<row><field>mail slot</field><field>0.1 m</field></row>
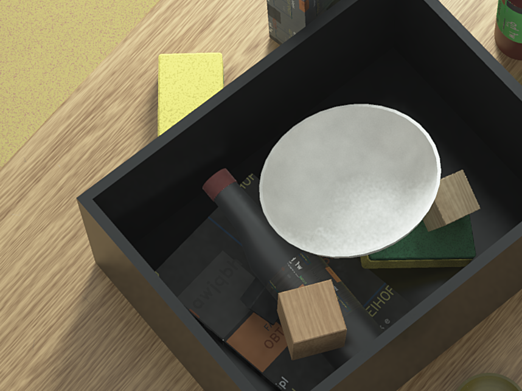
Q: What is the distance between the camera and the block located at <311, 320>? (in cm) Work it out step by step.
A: Real size ≈ 5.8 cm
Edge pixels: (282, 327), (341, 311)
Size in pixels = sqrt((341 - 282)^2 + (327 - 311)^2) = 61 px
Focal length ≈ 2210 px
Distance = focal length * real size / size in pixels = 2210 * 5.8 / 61 = 210.1 cm
